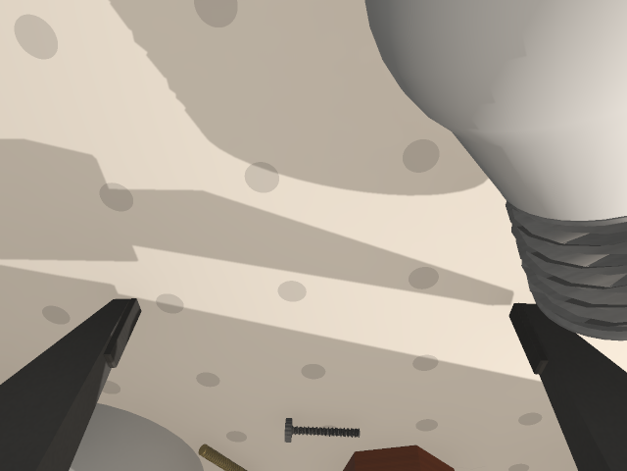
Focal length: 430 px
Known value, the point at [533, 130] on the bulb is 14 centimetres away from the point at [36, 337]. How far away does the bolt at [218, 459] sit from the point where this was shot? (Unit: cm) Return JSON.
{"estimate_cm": 15.9}
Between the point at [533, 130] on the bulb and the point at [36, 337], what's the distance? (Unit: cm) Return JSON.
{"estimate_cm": 14}
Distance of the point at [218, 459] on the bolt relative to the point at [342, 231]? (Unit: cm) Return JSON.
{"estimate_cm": 11}
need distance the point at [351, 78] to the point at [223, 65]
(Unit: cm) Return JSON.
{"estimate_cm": 2.4}
